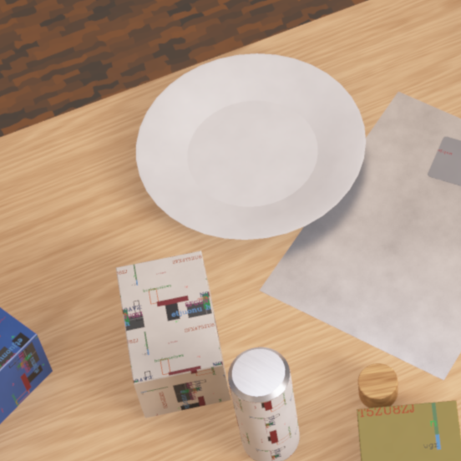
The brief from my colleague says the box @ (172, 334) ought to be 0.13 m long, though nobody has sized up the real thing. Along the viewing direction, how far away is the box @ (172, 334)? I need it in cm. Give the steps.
True span ≈ 14.2 cm
Edges: (157, 260), (185, 409)
Span in pixels = √((185 − 157)² + (409 − 260)²) = 152 px
Focal length ≈ 1540 px
Depth = focal length × true span / span in pixels = 1540 × 14.2 / 152 = 143.9 cm
